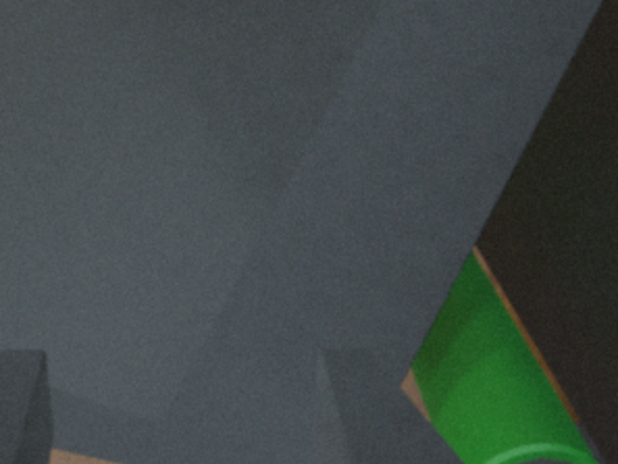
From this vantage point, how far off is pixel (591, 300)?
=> 33.4 inches.
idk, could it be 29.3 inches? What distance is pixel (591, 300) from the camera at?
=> 33.4 inches.
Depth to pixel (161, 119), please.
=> 16.5 inches.
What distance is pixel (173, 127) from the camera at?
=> 16.6 inches.
